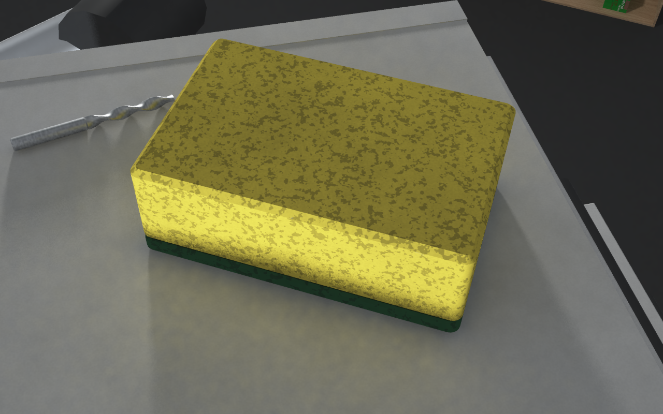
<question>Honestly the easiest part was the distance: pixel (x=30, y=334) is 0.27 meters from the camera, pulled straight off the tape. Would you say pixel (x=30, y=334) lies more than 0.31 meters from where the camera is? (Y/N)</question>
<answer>N</answer>
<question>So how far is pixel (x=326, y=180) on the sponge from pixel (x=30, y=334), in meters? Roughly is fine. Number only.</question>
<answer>0.11</answer>
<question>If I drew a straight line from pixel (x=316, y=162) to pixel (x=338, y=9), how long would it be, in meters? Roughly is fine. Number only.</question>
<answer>2.15</answer>
